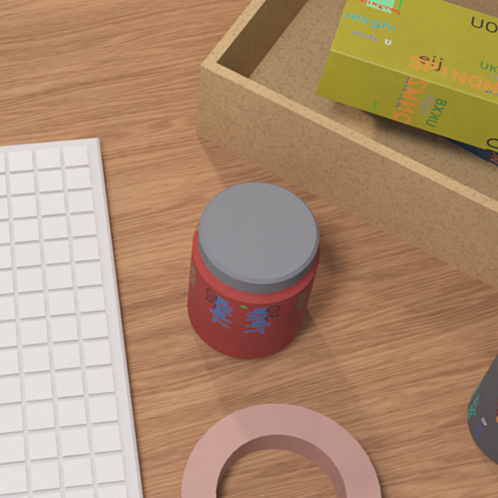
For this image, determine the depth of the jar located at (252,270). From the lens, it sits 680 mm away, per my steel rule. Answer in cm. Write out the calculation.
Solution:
Depth = 68.0 cm (given)
No estimate is needed, so the answer is 68.0 cm.
